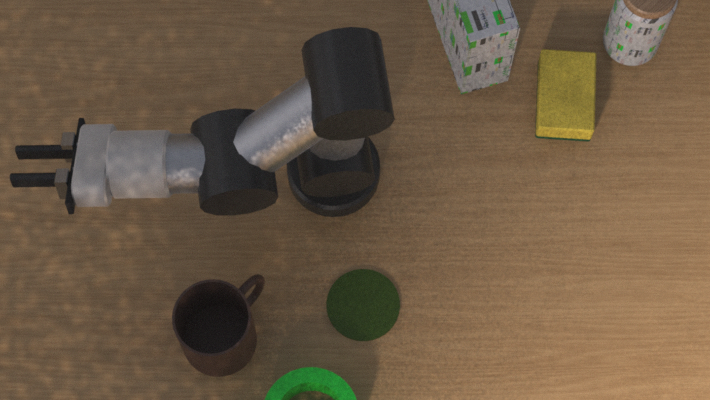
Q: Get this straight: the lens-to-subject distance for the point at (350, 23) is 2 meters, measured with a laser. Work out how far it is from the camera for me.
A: 2 meters
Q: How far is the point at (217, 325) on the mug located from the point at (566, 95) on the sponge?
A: 0.51 meters
